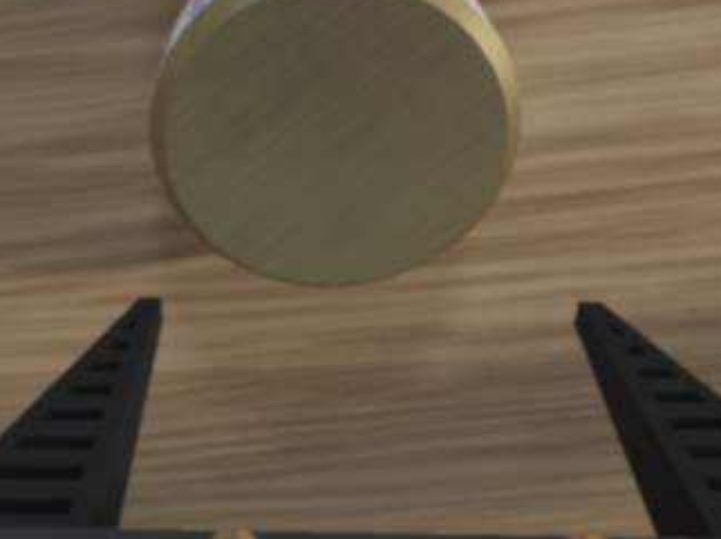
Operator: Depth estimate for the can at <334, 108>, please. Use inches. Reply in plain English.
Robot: The range from the camera to the can at <334, 108> is 6.5 inches.
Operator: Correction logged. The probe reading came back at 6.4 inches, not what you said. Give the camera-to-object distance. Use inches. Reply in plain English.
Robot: The distance between the lens and the can at <334, 108> is 6.4 inches.
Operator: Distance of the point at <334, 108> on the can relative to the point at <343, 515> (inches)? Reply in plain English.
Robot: The distance from the point at <334, 108> on the can to the point at <343, 515> is 7.4 inches.
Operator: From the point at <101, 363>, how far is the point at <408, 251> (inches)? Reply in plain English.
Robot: Between the point at <101, 363> and the point at <408, 251>, the distance is 3.7 inches.
